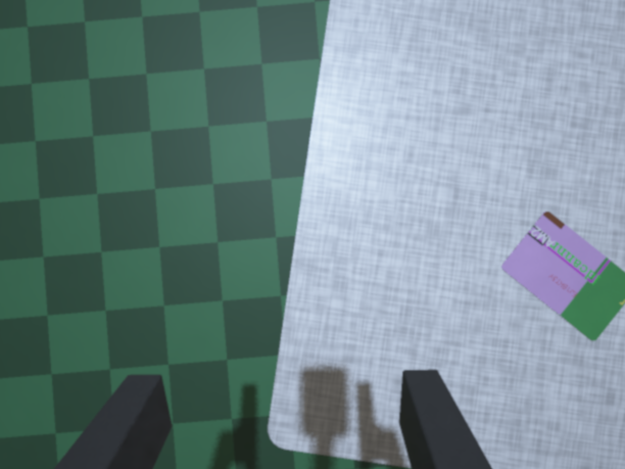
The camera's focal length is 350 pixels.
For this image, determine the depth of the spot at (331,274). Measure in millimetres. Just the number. 254
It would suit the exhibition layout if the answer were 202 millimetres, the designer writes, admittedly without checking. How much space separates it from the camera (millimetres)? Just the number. 254
